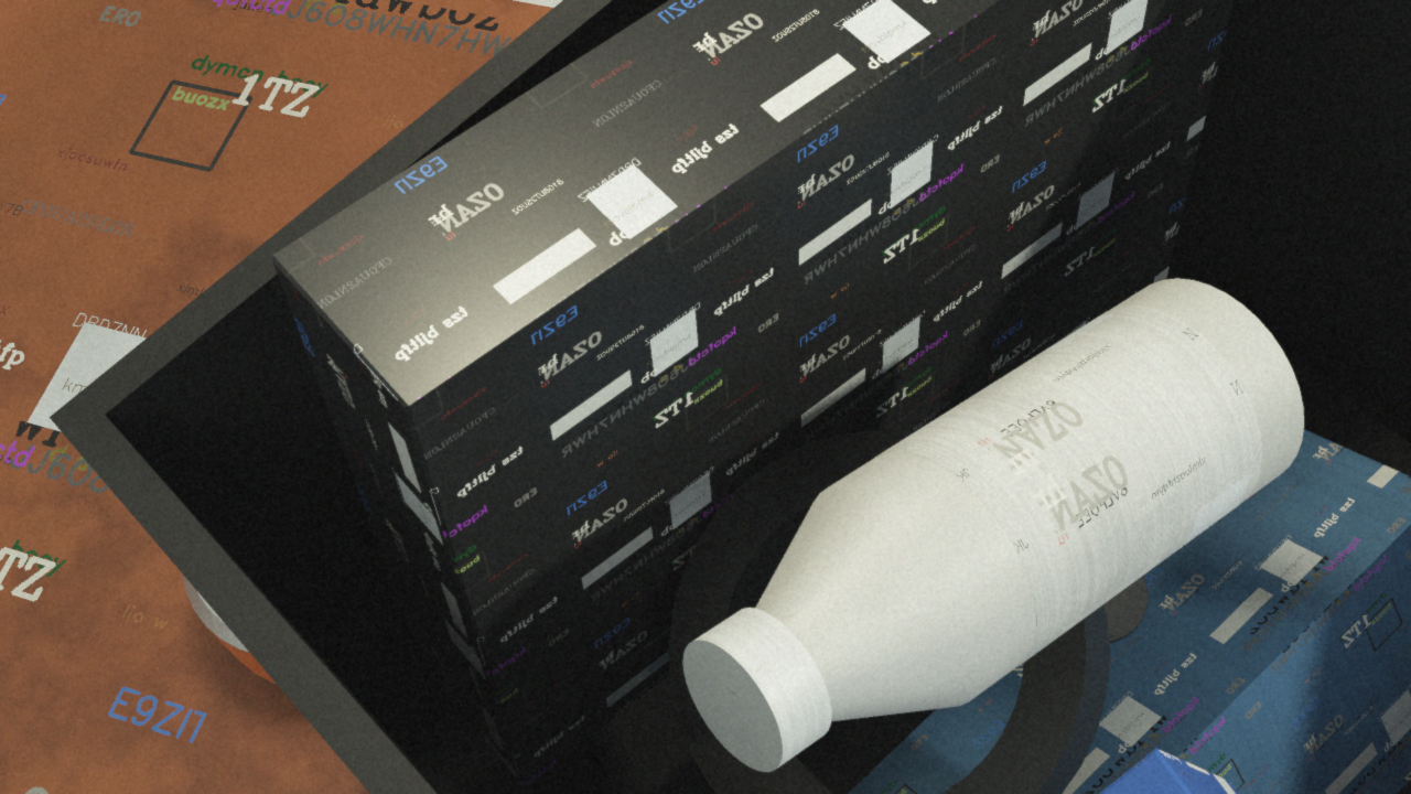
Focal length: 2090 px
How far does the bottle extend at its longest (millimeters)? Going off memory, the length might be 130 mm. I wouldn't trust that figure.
~153 mm

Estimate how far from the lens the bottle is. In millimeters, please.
~421 mm

